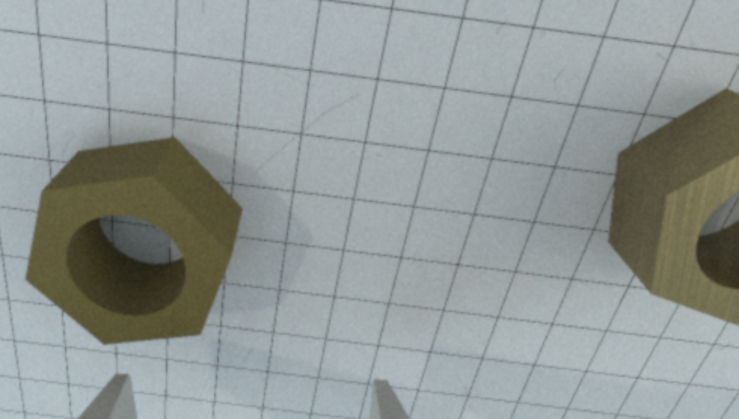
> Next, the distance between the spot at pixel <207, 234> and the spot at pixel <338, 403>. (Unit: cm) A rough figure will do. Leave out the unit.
7
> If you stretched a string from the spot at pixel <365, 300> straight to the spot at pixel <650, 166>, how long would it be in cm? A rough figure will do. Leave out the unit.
7
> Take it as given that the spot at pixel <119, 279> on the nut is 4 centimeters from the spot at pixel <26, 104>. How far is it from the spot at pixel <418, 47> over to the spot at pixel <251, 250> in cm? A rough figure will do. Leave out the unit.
6
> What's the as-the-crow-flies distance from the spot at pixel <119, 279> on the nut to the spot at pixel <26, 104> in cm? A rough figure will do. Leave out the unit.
4
